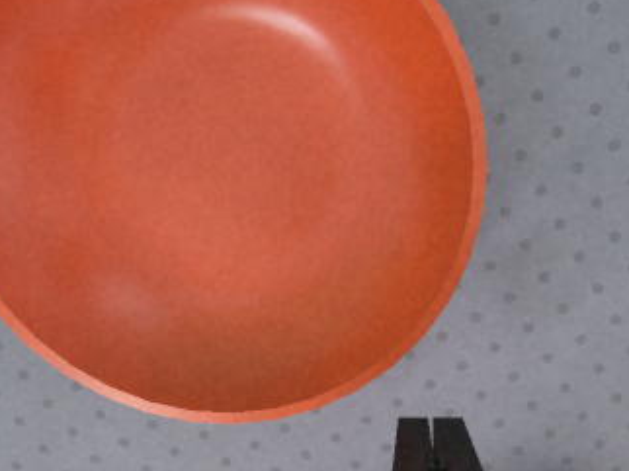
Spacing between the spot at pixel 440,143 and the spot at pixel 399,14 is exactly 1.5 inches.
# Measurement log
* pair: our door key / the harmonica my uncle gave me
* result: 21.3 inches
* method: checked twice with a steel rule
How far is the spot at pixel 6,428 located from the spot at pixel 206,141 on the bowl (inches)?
The segment joining the spot at pixel 206,141 on the bowl and the spot at pixel 6,428 has a length of 5.4 inches.
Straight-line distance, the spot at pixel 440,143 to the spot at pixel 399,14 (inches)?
The straight-line distance between the spot at pixel 440,143 and the spot at pixel 399,14 is 1.5 inches.
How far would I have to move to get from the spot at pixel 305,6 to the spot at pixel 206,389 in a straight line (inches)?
Measured point to point, the spot at pixel 305,6 and the spot at pixel 206,389 are 4.9 inches apart.
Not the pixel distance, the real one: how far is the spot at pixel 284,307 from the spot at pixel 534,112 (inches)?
Measured point to point, the spot at pixel 284,307 and the spot at pixel 534,112 are 4.2 inches apart.
